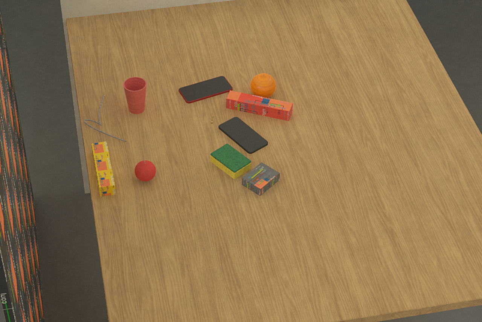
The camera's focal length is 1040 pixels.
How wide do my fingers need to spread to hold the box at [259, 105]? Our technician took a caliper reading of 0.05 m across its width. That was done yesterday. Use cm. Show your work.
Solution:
Real span = 5.0 cm (given)
There's nothing to calculate: the width is 5.0 cm.
